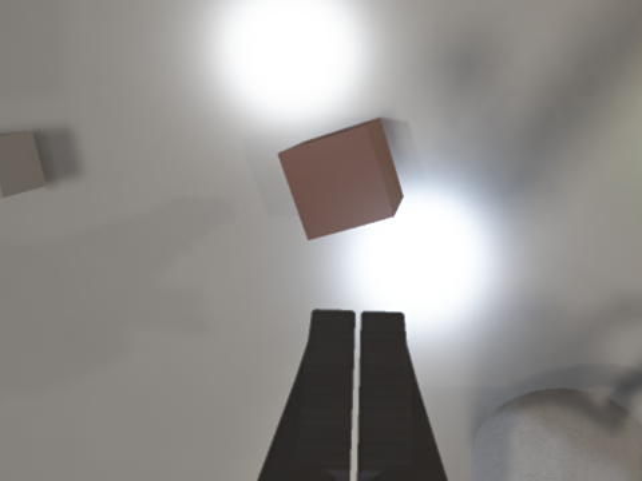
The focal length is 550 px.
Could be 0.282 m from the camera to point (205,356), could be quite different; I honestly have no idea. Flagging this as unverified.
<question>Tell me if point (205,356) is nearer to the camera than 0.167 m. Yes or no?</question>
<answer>no</answer>
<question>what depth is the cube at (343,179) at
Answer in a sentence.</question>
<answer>I'd estimate 0.178 m.</answer>
